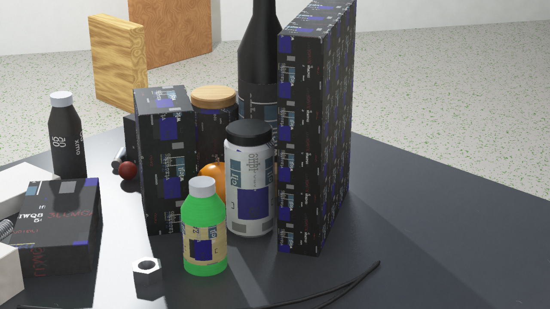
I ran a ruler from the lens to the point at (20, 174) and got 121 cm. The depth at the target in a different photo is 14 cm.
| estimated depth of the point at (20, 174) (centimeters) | 121 |
